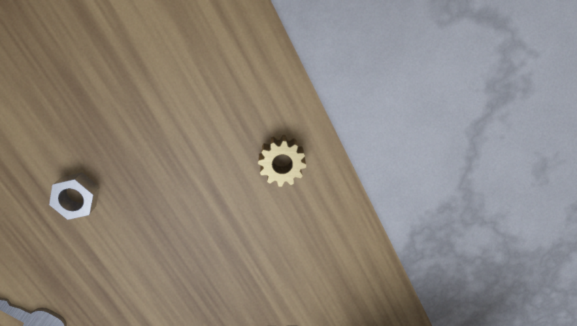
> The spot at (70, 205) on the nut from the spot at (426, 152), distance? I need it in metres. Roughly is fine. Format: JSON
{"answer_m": 0.18}
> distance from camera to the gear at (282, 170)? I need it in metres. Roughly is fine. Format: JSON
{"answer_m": 0.23}
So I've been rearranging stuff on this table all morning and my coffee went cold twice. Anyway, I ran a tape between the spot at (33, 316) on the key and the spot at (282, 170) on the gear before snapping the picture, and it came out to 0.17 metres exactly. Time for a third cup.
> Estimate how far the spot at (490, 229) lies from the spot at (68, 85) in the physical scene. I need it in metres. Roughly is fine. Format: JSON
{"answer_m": 0.24}
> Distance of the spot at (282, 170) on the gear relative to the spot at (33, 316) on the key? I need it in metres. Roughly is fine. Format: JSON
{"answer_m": 0.17}
